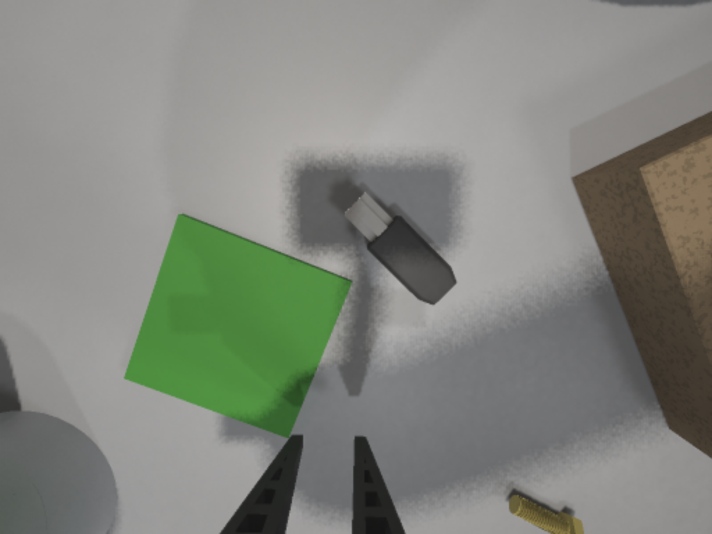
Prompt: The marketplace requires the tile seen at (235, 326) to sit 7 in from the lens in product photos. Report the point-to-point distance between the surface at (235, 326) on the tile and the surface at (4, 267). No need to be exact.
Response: 4 in

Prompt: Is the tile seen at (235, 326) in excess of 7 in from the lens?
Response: no

